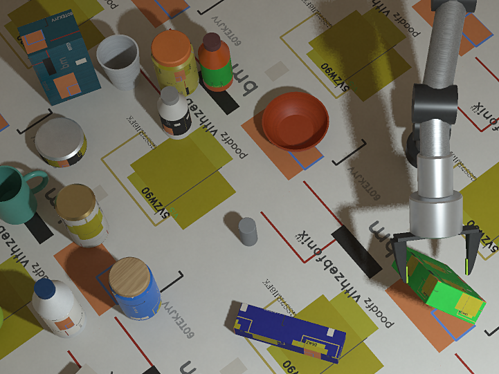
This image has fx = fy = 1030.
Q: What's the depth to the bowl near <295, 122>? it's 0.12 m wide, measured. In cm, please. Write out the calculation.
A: Real span = 12.0 cm, as given
Edge pixels: (262, 122), (329, 122)
Span in pixels = 329 - 262 = 67 px
Depth = focal length × real span / span in pixels = 1030 × 12.0 / 67 = 184.5 cm
